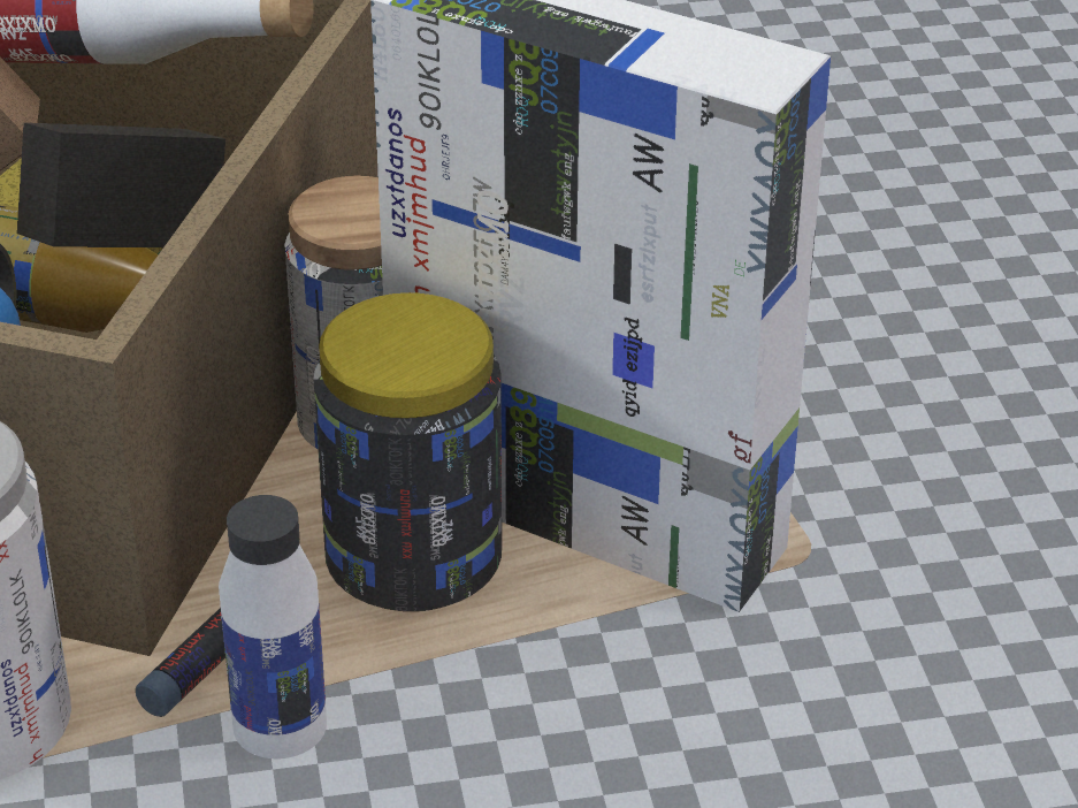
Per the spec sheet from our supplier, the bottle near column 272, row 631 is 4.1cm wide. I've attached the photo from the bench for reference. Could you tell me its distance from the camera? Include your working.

Real size ~ 4.1 cm, as given
Endpoints: (223, 630), (318, 622)
Size in the image = sqrt((318 - 223)**2 + (630 - 622)**2) = 95 px
Focal length ~ 2450 px
Distance from the camera = focal length * real size / size in the image = 2450 * 4.1 / 95 = 105.7 cm
